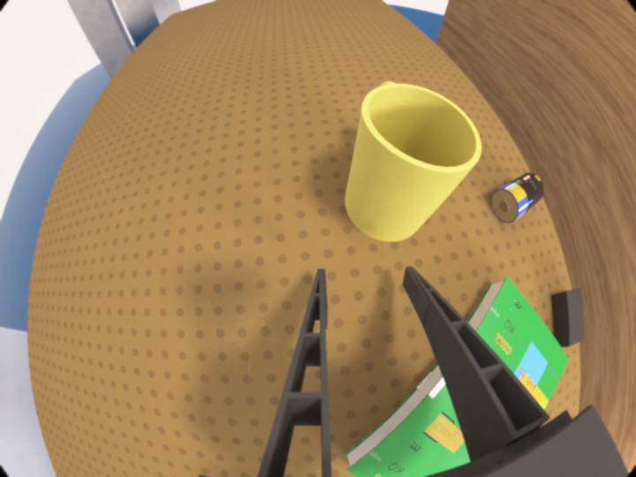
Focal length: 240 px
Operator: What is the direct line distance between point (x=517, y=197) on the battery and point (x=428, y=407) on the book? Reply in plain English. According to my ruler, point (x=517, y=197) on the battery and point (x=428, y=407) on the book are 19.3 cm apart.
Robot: 19.3 cm
